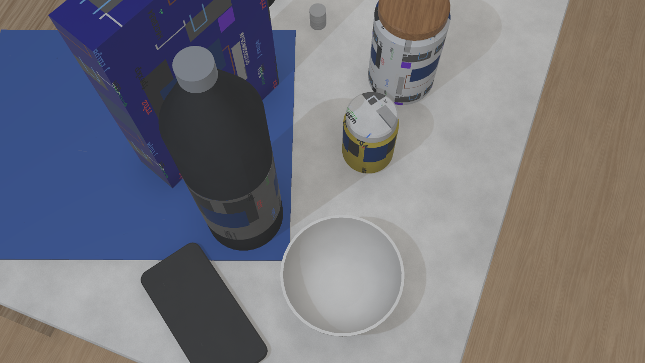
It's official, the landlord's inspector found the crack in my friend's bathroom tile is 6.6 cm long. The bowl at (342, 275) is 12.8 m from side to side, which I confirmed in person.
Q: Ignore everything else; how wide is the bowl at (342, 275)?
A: It looks closer to 12.8 cm, so I'd double-check that 12.8 m.
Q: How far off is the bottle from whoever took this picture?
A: Roughly 50.8 cm.
